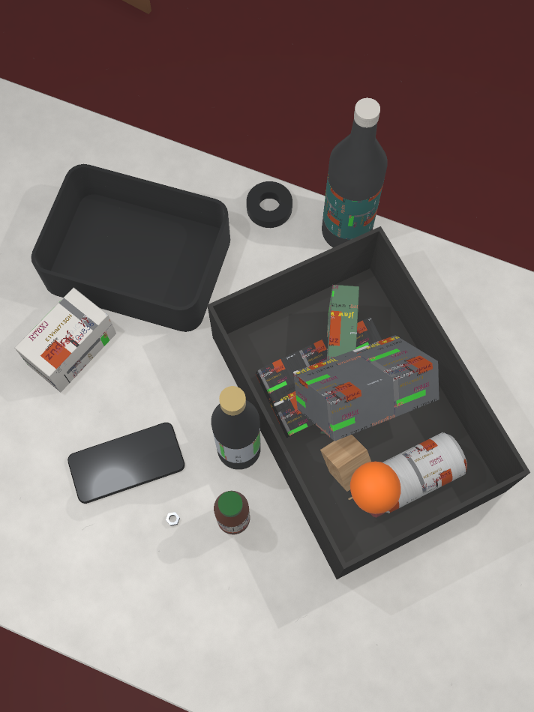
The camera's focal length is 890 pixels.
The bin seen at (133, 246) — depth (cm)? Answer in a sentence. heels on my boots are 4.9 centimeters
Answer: The camera is separated from the bin seen at (133, 246) by 132.4 centimeters.
